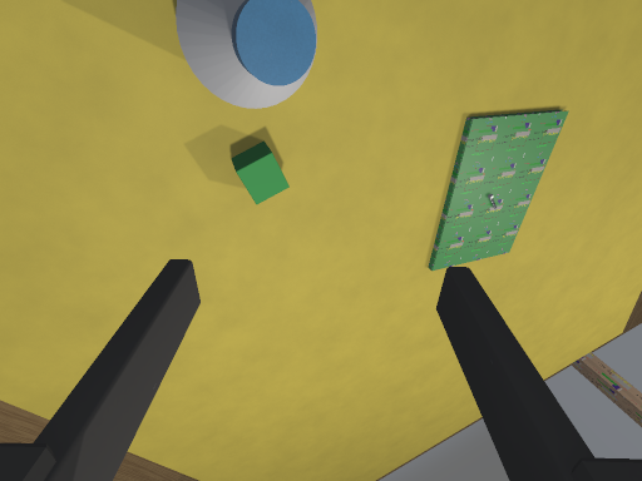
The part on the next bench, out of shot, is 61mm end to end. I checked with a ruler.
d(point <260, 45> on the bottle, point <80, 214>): 271mm
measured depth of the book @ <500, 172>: 439mm
